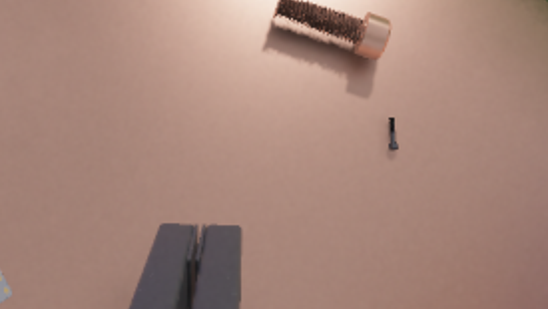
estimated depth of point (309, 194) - 38.6 cm
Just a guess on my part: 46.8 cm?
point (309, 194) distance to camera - 38.6 cm
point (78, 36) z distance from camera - 38.9 cm
